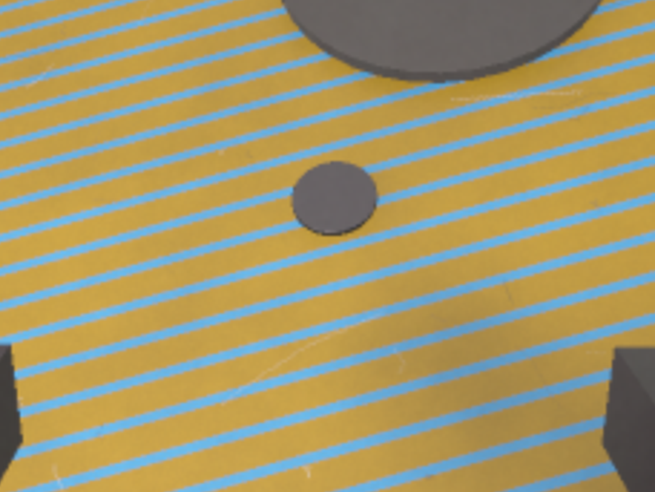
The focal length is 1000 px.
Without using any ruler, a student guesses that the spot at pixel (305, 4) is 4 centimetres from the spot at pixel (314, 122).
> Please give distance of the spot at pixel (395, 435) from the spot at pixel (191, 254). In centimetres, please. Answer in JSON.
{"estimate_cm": 7.1}
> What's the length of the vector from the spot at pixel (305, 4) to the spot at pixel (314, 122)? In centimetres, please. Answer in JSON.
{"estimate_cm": 3.9}
